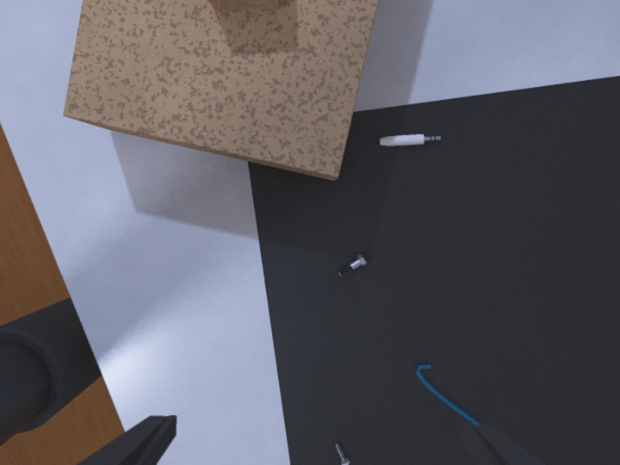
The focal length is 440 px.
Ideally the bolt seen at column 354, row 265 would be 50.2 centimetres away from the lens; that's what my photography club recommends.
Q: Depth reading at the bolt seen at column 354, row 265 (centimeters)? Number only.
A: 36.1
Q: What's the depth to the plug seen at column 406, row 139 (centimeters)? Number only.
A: 35.2
